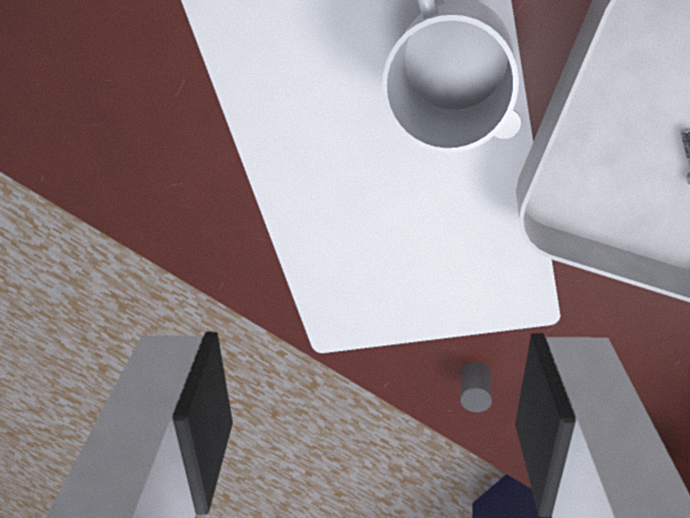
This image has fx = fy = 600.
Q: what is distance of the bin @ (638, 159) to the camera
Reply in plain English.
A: The bin @ (638, 159) is at a depth of 461 mm.
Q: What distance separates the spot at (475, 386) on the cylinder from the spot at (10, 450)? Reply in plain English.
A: A string stretched from the spot at (475, 386) on the cylinder to the spot at (10, 450) would measure 2252 mm.
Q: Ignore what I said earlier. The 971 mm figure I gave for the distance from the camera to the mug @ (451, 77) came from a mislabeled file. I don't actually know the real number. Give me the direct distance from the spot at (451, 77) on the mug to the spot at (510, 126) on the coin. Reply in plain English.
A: The Euclidean distance from the spot at (451, 77) on the mug to the spot at (510, 126) on the coin measures 62 mm.
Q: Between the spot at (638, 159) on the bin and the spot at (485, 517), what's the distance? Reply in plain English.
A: The vector from the spot at (638, 159) on the bin to the spot at (485, 517) has a length of 1591 mm.
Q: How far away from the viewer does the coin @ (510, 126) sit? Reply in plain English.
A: The camera sees the coin @ (510, 126) at a depth of 471 mm.
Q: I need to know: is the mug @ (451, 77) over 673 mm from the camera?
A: No.
